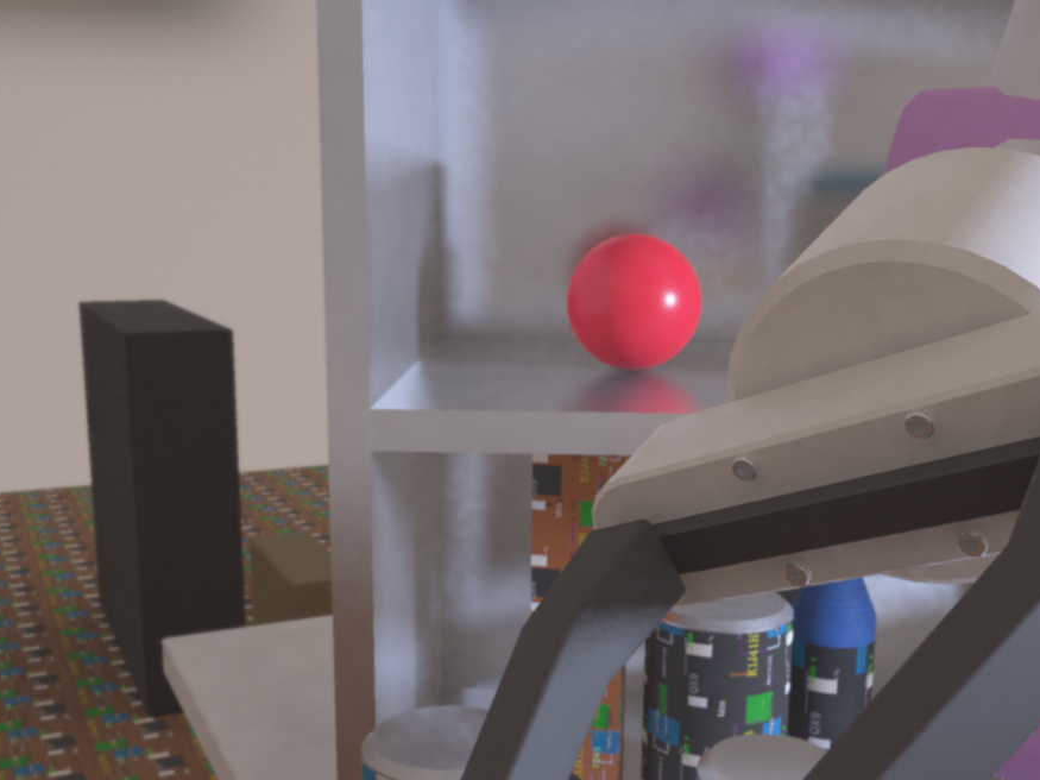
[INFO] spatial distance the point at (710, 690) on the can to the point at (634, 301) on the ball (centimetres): 19.1
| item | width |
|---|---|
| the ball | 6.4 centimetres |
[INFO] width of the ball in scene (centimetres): 6.4
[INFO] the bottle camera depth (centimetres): 66.2
